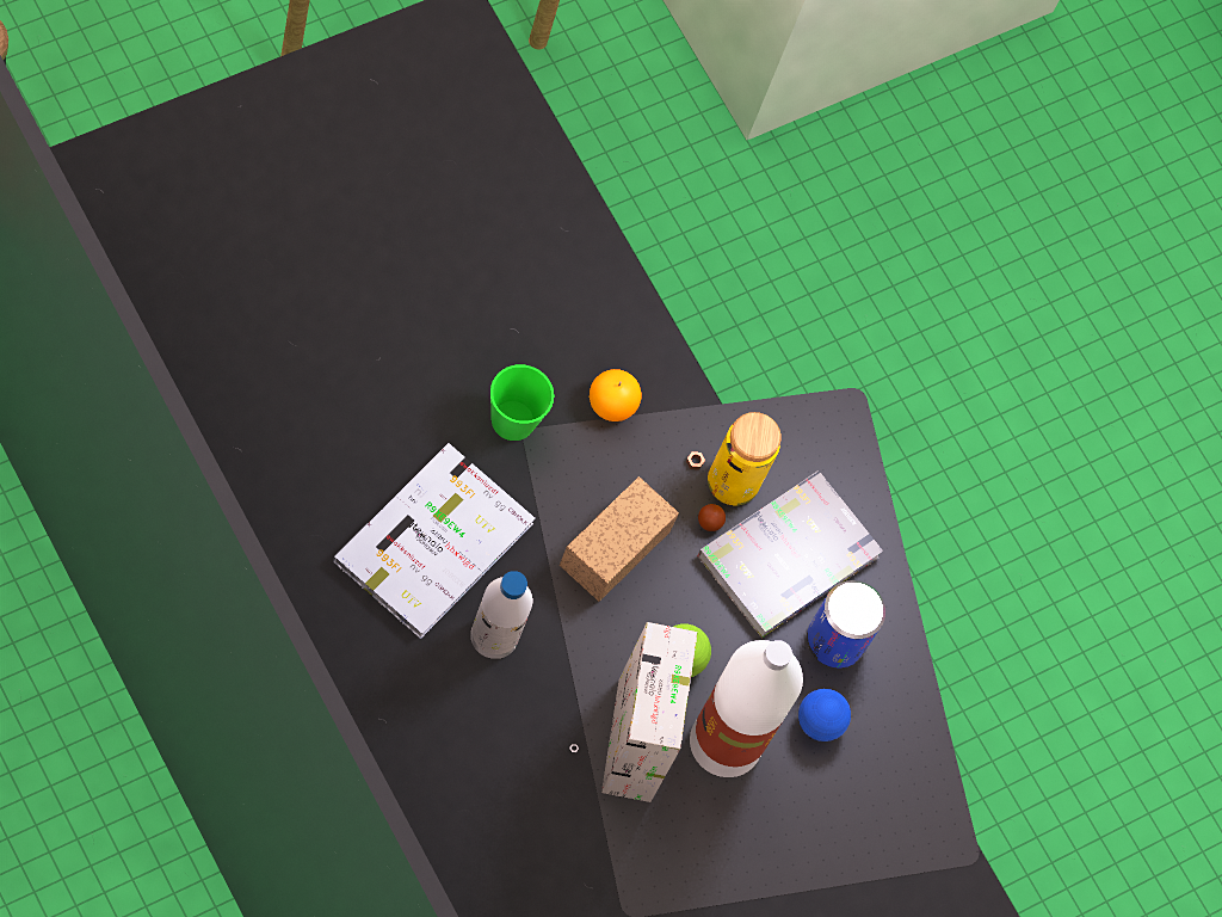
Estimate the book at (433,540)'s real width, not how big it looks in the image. The physical width of the book at (433,540) comes out to 0.14 metres.
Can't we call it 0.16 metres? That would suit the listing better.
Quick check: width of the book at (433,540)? Width-wise, the book at (433,540) comes in at 0.14 metres.
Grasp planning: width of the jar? The true width of the jar is 0.06 metres.
